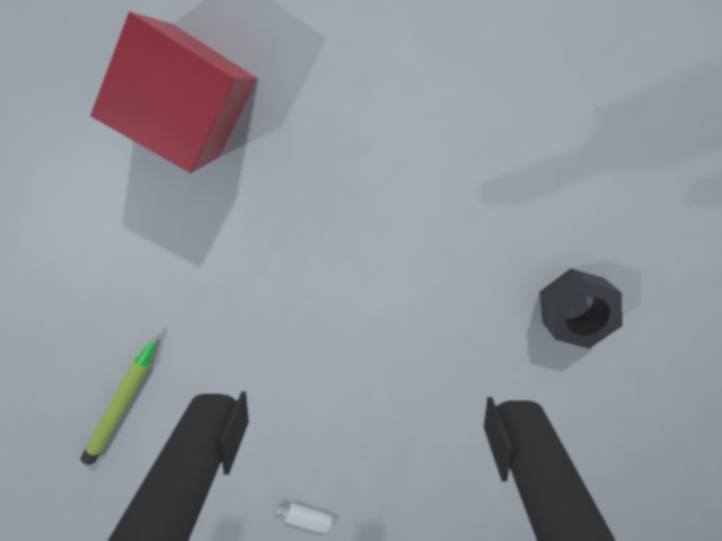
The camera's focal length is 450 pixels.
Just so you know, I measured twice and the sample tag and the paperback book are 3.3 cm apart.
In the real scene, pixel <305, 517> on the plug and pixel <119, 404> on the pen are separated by 13 cm, point to point.
